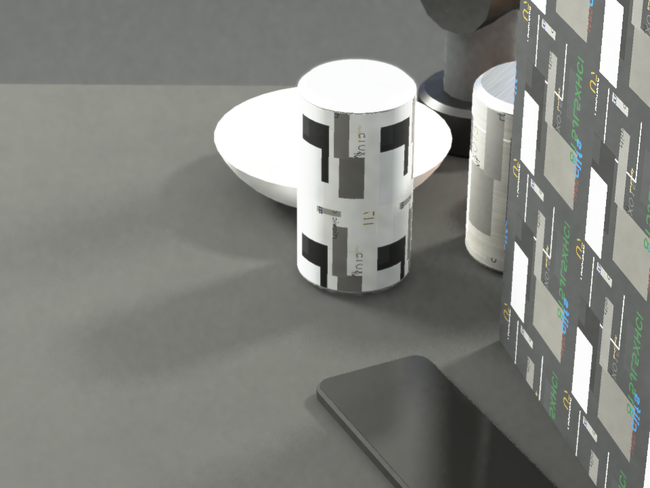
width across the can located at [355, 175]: 0.06 m
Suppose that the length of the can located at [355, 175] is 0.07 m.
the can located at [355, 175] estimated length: 0.07 m
